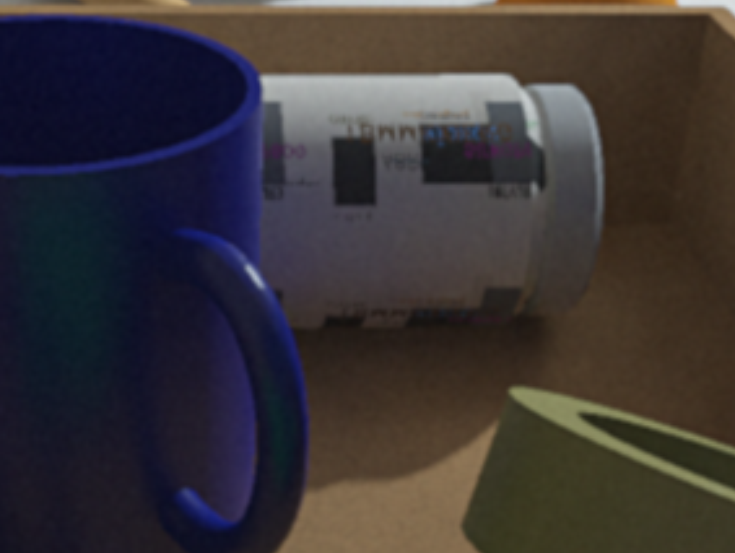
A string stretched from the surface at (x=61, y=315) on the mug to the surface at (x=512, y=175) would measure 15.9 centimetres.
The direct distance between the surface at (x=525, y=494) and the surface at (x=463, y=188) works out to 17.6 centimetres.
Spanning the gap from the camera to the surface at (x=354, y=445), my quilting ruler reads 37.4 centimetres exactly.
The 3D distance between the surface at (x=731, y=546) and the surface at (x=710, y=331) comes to 24.8 centimetres.
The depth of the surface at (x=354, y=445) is 37.4 centimetres.
